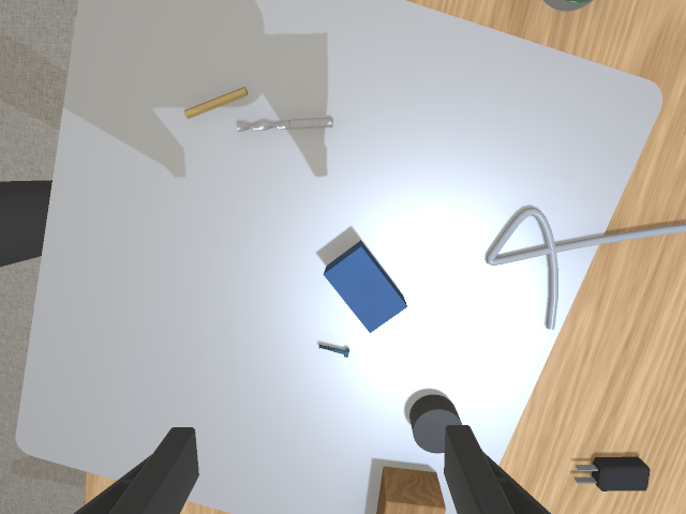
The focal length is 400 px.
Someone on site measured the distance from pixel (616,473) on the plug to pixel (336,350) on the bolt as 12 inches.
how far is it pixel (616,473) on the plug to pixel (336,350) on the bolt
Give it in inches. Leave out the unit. 12
